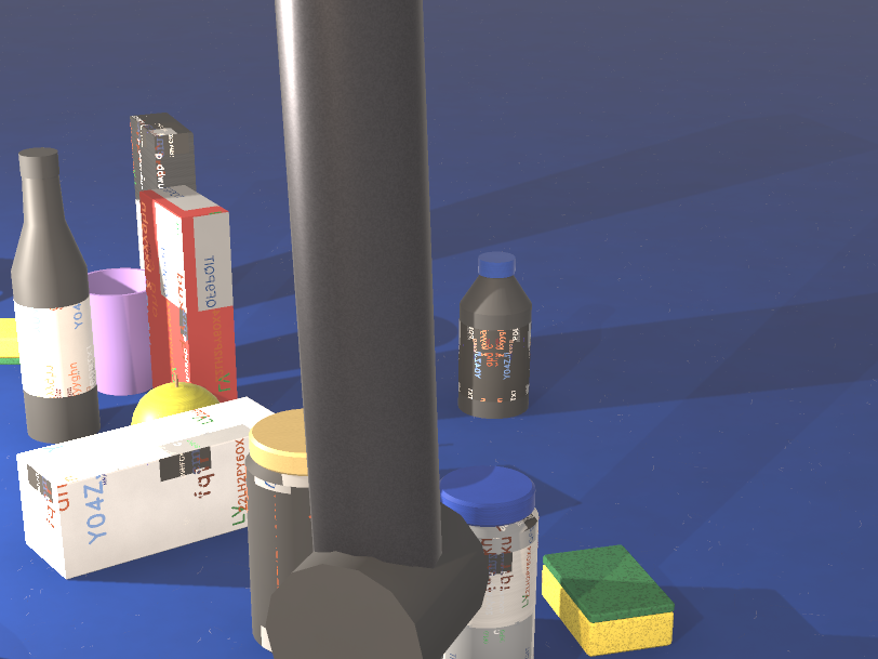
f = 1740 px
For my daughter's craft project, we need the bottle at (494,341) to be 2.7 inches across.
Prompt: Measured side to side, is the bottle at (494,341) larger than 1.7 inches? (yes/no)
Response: yes

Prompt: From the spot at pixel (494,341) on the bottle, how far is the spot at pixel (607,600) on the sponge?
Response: 14.9 inches

